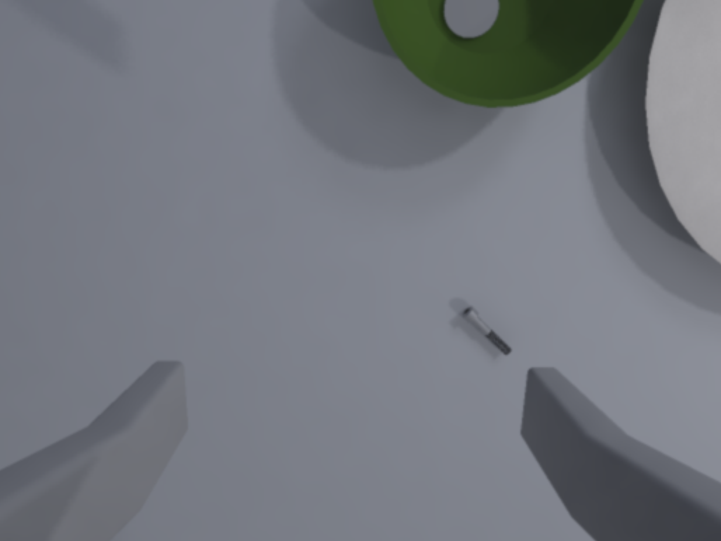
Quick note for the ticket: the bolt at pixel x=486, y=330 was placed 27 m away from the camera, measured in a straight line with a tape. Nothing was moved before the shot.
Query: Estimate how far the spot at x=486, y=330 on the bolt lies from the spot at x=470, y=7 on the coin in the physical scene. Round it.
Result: 15 cm
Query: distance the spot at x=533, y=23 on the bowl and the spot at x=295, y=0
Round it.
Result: 11 cm
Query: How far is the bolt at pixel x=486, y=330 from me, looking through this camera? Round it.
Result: That 27 m doesn't fit this picture. I'd estimate 27 cm.
